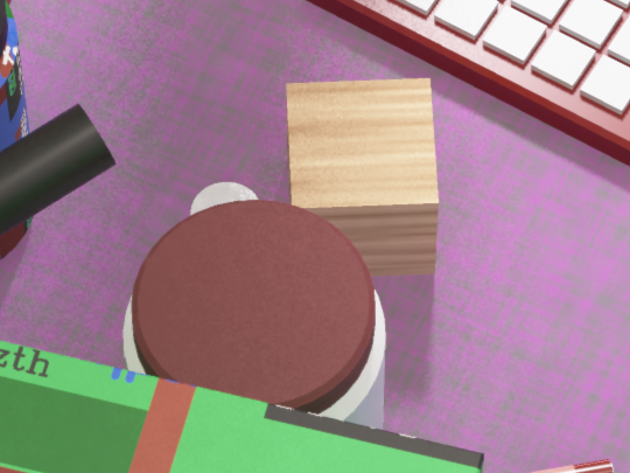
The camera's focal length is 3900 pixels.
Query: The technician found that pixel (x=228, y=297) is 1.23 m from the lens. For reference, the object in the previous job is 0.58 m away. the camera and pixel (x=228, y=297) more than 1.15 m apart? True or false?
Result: True
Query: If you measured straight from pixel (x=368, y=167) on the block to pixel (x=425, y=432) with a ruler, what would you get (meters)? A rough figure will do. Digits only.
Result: 0.09
